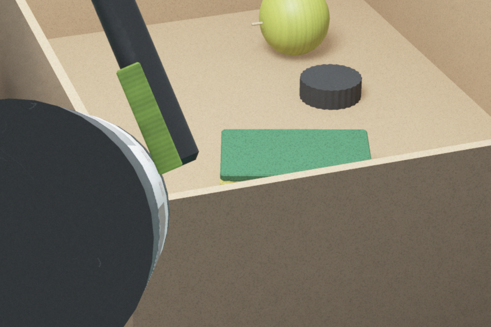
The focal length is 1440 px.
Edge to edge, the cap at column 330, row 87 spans 5.2 cm.
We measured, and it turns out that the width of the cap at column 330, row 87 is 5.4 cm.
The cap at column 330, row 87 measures 5.4 cm across.
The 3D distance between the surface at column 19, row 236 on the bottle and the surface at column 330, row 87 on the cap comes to 97 cm.
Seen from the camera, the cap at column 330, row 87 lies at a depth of 126.4 cm.
